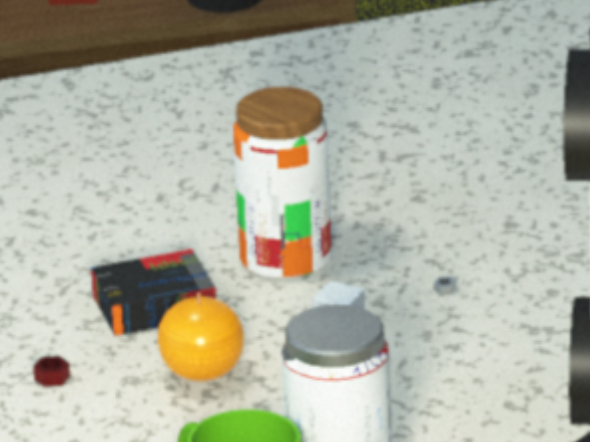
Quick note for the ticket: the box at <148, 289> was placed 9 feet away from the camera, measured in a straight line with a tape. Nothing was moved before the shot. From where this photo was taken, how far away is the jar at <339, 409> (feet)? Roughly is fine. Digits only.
8
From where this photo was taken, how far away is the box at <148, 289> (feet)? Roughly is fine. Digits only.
9
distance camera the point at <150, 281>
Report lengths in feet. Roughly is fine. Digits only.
9
